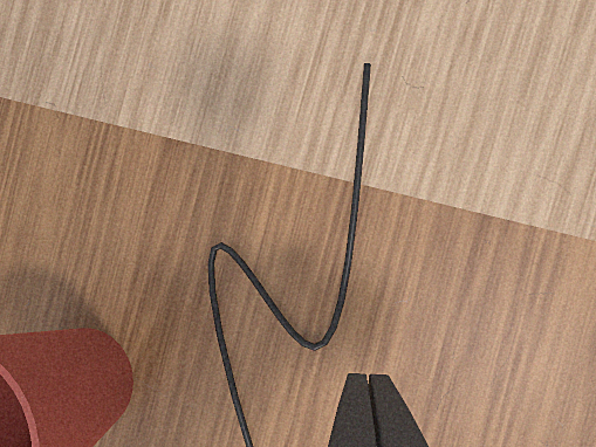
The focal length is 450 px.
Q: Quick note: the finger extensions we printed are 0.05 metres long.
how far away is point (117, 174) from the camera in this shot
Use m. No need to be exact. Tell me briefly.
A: Its depth is about 0.25 metres.
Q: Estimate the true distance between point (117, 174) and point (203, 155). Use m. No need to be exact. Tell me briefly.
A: My estimate is 0.05 metres.
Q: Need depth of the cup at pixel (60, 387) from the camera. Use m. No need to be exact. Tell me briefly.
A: Roughly 0.18 metres.
